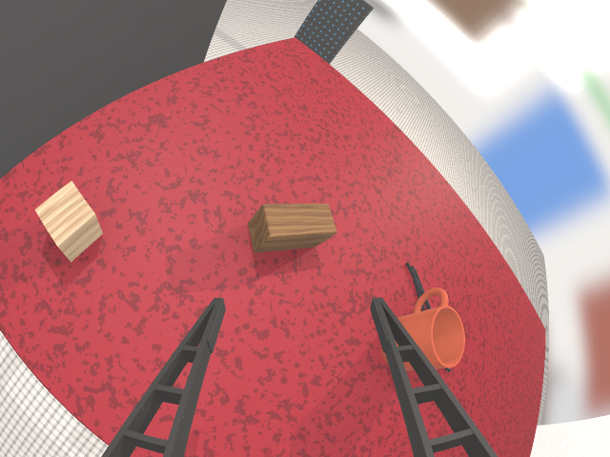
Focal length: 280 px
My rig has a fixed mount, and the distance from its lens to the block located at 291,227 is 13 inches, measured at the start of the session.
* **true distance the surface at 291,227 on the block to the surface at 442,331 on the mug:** 11.7 inches.
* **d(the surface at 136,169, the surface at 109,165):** 1.6 inches.
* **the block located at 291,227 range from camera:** 13 inches.
